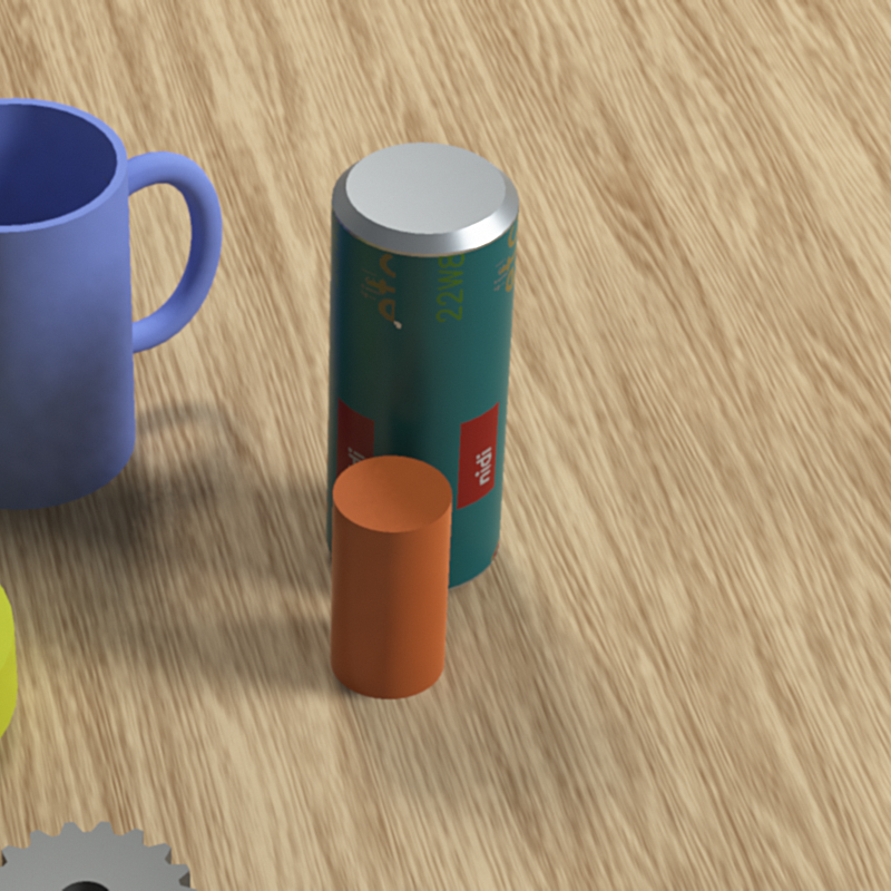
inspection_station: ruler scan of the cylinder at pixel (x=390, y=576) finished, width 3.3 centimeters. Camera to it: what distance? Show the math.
Real span: about 3.3 cm (given)
Edge pixels: (331, 575), (447, 579)
Apparent span = sqrt((447 - 331)^2 + (579 - 575)^2) = 116 px
Focal length: about 3440 px
Depth = focal length * real span / apparent span = 3440 * 3.3 / 116 = 97.9 cm
